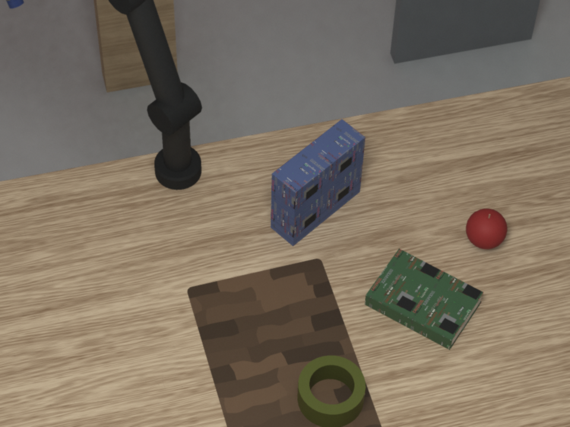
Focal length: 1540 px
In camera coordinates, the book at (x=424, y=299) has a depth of 2.71 m.
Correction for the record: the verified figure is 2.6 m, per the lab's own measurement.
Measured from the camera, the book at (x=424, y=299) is 2.6 m away.
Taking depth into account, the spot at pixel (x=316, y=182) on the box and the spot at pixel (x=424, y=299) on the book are 0.27 m apart.
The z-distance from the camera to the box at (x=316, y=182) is 2.6 m.
